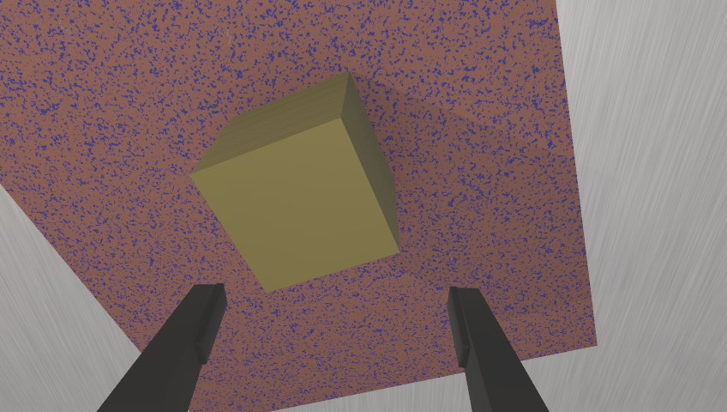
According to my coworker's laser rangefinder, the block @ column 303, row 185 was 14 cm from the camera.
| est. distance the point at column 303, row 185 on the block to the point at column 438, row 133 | 7 cm. |
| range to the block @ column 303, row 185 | 14 cm. |
